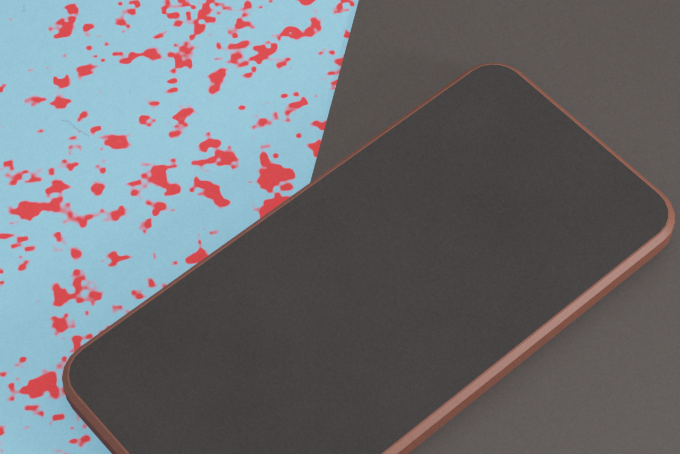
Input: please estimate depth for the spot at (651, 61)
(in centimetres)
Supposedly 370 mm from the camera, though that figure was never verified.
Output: 51.1 cm
